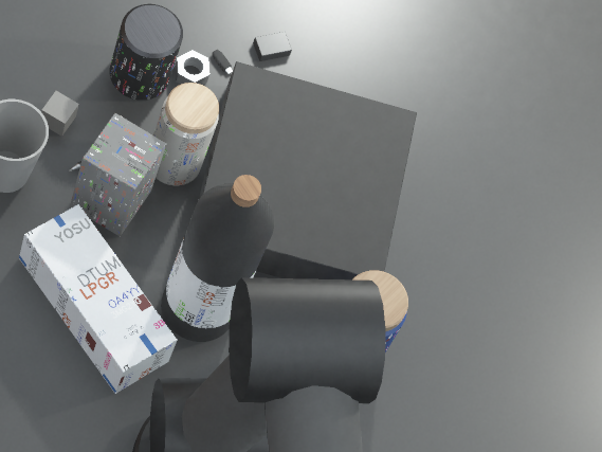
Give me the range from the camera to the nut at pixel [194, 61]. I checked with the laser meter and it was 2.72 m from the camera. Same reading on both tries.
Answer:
2.72 m
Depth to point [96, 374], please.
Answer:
~2.54 m
